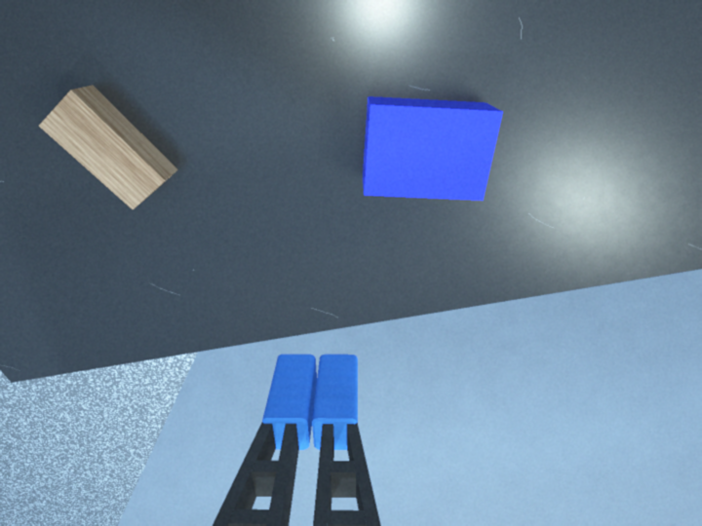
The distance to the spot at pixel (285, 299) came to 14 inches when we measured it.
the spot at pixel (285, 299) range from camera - 14 inches
